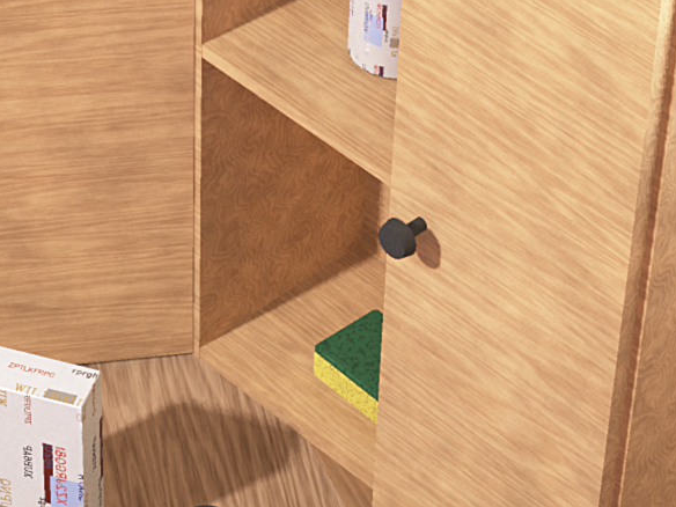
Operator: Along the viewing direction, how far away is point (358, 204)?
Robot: 8.4 feet
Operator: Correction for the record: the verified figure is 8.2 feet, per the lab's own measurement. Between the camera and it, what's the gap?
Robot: 8.2 feet
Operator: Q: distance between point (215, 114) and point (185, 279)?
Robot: 0.5 feet
